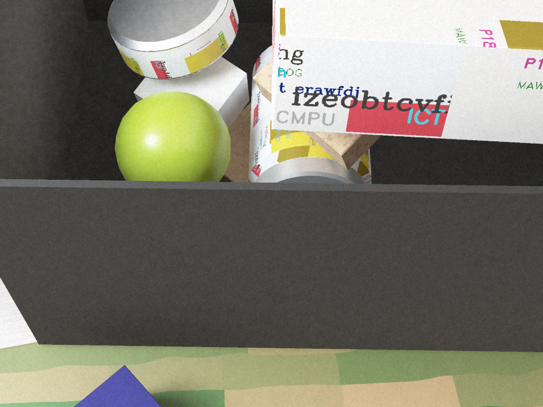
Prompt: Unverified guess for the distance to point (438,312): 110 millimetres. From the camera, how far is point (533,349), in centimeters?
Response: 62.2 cm

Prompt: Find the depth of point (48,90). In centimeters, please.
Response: 62.1 cm

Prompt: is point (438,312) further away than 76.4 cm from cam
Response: no

